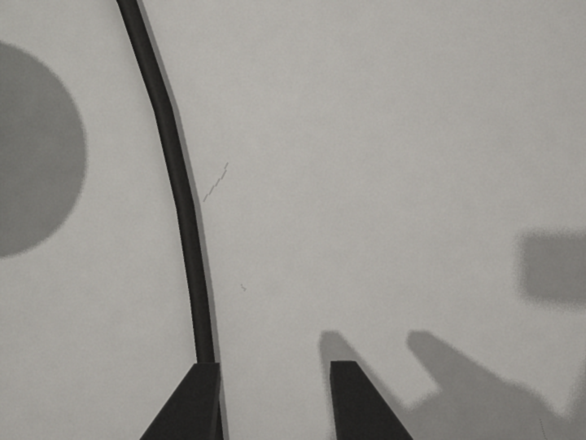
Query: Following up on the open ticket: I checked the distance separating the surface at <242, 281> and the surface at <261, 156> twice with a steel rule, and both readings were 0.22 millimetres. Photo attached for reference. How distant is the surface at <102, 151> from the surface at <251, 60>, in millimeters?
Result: 66 millimetres
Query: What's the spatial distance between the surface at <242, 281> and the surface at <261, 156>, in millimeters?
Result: That 0.22 millimetres doesn't fit this picture. I'd estimate 48 millimetres.
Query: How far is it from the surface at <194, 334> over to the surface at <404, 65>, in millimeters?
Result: 126 millimetres
